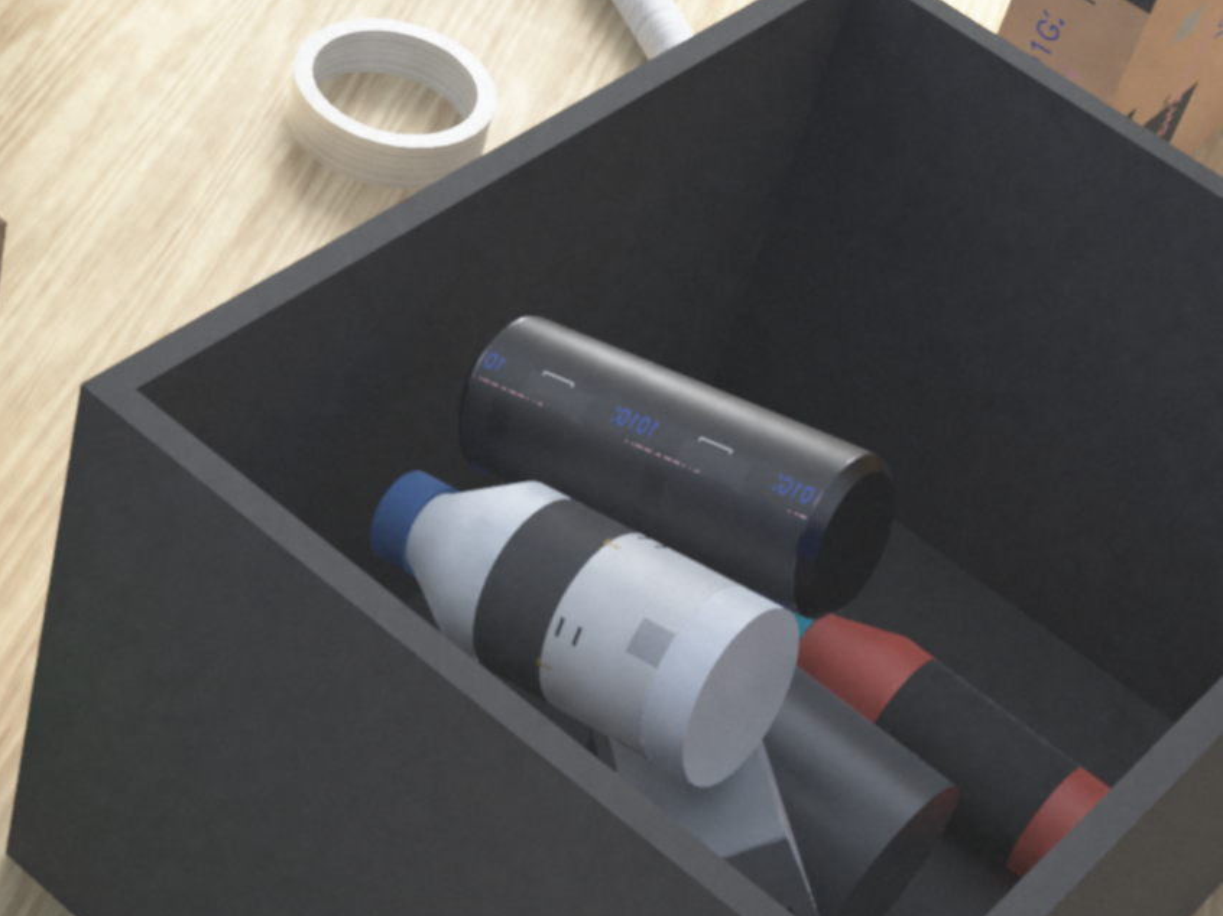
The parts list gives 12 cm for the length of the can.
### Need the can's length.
12 cm

